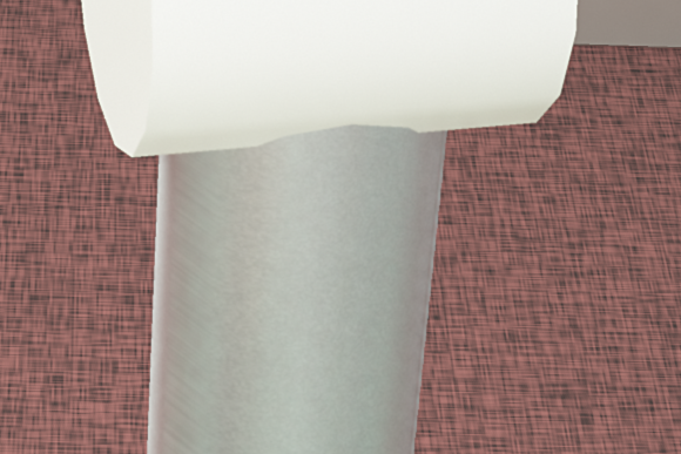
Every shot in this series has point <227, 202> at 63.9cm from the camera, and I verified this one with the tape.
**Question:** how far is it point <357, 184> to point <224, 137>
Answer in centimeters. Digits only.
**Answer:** 3.1

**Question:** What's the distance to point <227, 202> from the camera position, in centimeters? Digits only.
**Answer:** 63.9

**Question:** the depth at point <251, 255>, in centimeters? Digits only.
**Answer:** 64.4

